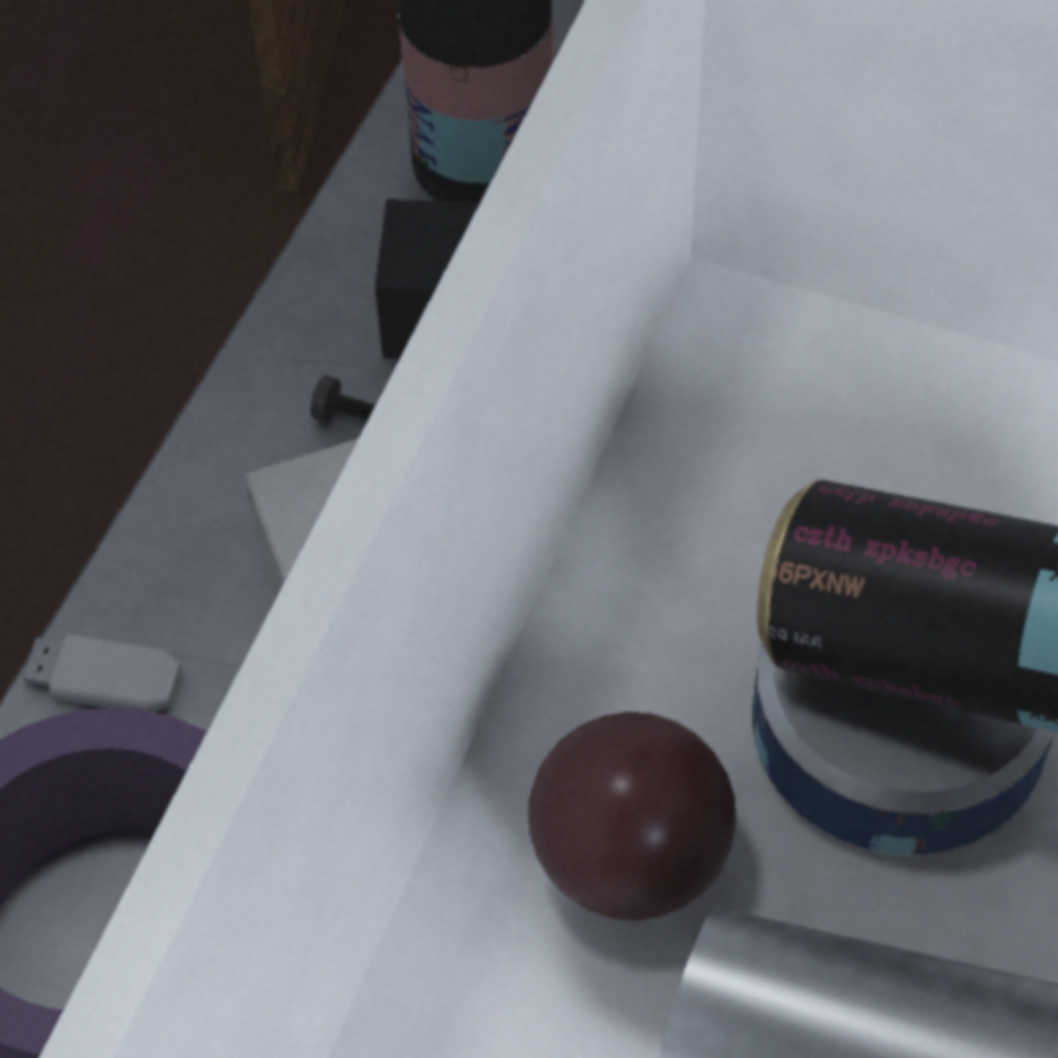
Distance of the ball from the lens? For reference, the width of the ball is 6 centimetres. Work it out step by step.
True span ~ 6.0 cm (given)
Opposite edges: (558, 889), (705, 743)
Span in pixels = sqrt((705 - 558)**2 + (889 - 743)**2) = 207 px
Focal length ~ 2520 px
Distance from the camera = focal length * true span / span in pixels = 2520 * 6.0 / 207 = 73.0 cm
